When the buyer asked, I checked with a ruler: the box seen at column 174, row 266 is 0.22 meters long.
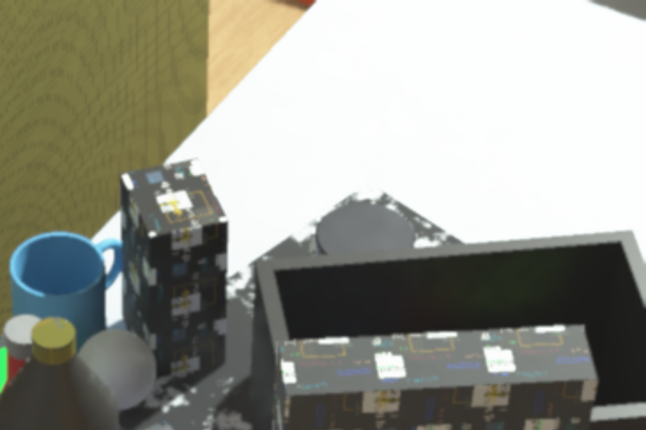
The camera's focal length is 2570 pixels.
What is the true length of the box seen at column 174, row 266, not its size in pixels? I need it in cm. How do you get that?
Real size ≈ 22.0 cm (your figure)
So the length is 22.0 cm.
